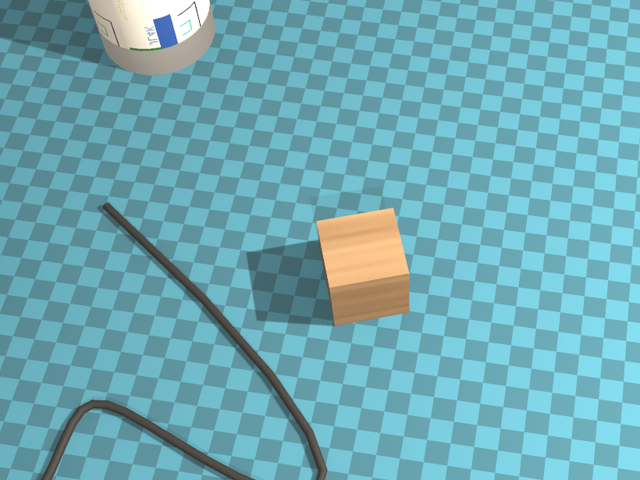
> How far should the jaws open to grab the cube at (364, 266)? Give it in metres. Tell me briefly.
The cube at (364, 266) has a width of 0.029 metres.
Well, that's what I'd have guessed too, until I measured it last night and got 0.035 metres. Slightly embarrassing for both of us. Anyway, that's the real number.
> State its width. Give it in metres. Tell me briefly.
The true width of the cube at (364, 266) is 0.035 metres.
